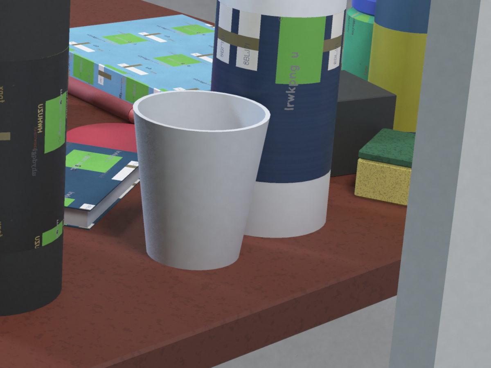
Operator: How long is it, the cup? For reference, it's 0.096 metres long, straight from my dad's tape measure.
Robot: It's 0.096 metres long.
